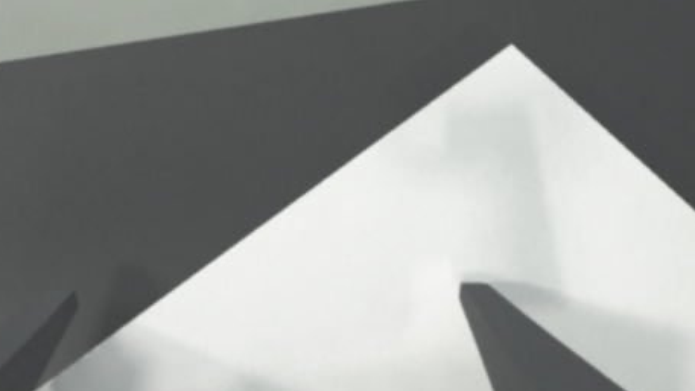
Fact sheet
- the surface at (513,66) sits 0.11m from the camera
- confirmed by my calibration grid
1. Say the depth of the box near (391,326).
0.084m
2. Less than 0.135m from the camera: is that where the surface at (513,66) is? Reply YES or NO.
YES
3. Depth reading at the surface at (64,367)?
0.088m
